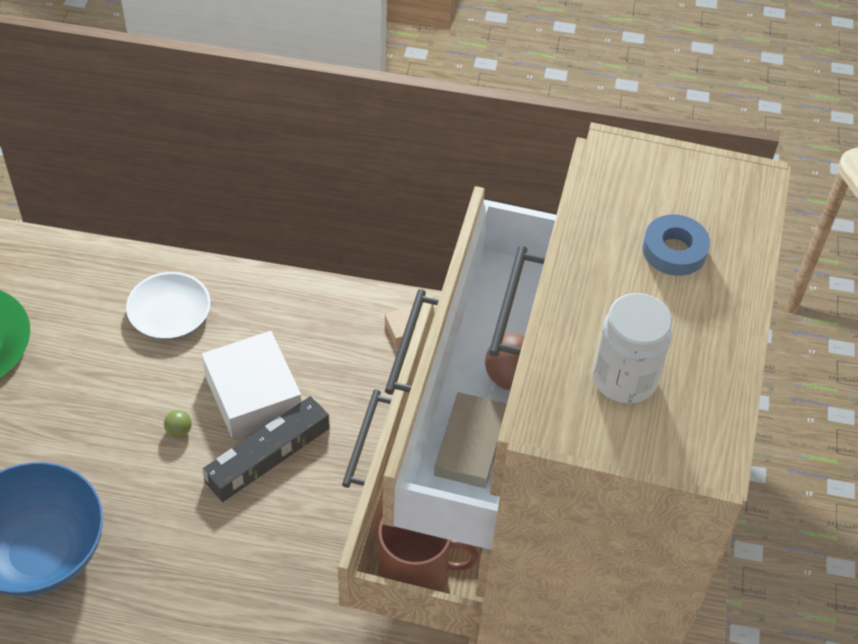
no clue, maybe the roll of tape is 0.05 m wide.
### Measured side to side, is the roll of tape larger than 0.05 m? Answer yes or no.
yes

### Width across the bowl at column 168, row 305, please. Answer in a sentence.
The physical width of the bowl at column 168, row 305 comes out to 0.12 m.

